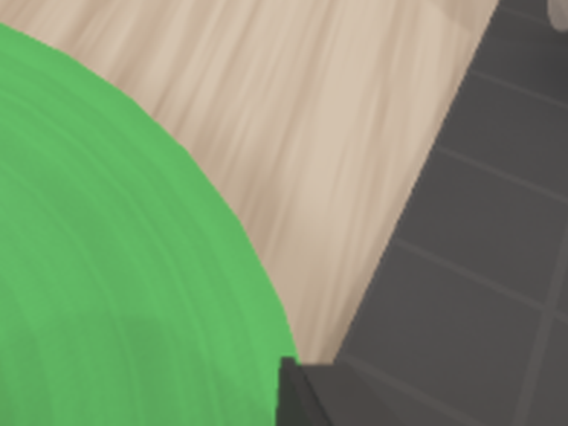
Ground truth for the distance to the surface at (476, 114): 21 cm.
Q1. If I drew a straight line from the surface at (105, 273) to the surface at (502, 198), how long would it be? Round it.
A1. 9 cm

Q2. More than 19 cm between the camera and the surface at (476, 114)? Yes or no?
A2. yes

